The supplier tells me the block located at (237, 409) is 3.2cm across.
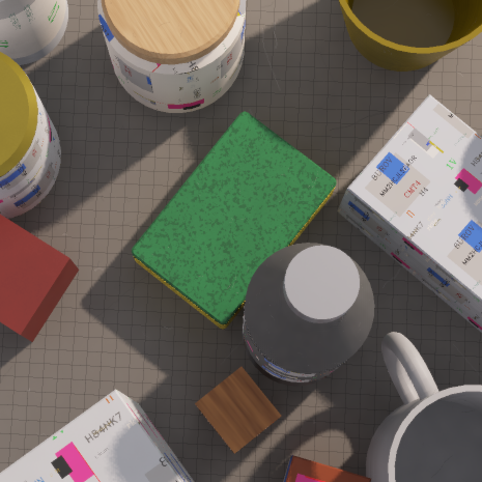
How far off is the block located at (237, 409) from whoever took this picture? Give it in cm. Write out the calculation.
Real span ~ 3.2 cm (from the question)
Edge pixels: (214, 429), (261, 391)
Apparent span = sqrt((261 - 214)**2 + (429 - 391)**2) = 60 px
Focal length ~ 1450 px
Depth = focal length * real span / apparent span = 1450 * 3.2 / 60 = 77.3 cm
